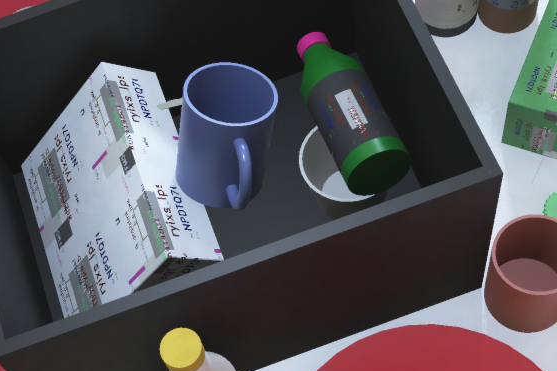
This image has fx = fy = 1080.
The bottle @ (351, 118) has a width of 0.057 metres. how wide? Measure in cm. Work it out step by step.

True size ≈ 5.7 cm (as stated)
There's nothing to calculate: the width is 5.7 cm.
